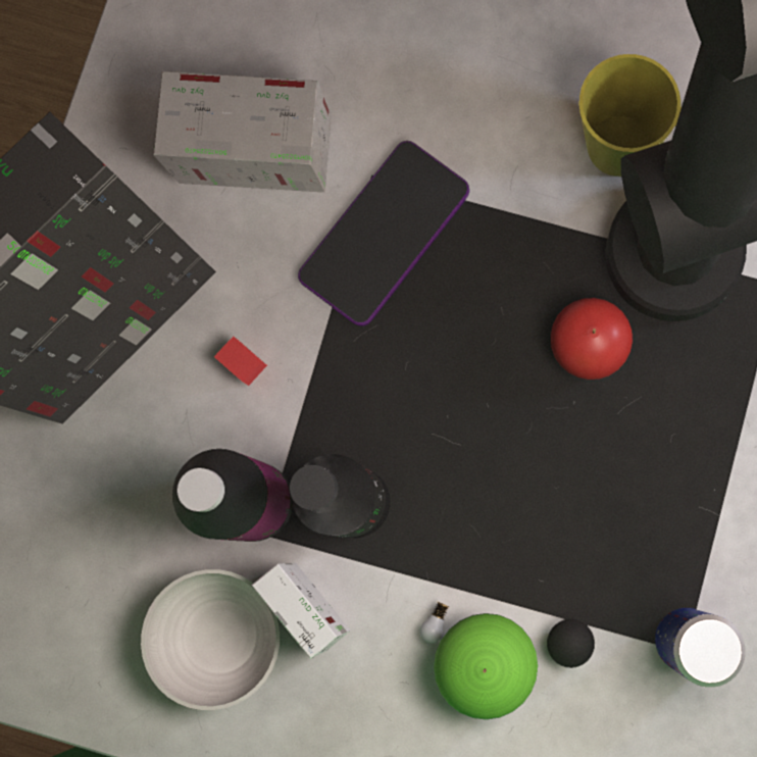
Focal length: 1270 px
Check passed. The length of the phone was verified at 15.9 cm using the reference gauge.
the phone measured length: 15.9 cm
